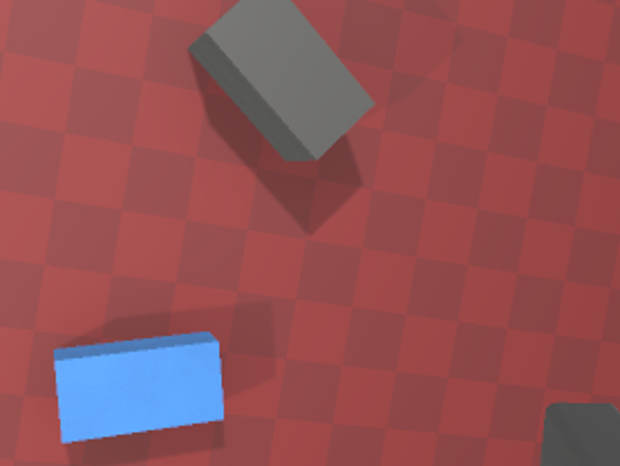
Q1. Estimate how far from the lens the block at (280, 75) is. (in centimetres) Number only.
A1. 36.2

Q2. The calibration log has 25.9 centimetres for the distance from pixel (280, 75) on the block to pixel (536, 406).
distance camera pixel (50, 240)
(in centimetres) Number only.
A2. 42.1

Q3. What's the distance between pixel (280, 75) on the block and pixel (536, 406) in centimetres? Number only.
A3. 25.9

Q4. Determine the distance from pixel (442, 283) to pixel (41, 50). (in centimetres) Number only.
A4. 24.7

